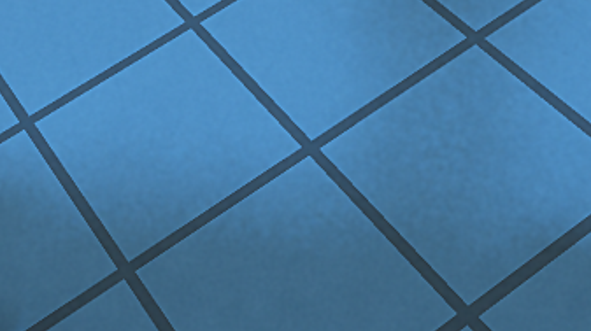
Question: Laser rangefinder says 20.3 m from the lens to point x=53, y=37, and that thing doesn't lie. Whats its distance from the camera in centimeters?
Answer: 20.3 m can't be right. It looks like about 20.3 centimetres.

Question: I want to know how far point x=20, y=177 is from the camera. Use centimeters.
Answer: Approx. 18.2 centimetres

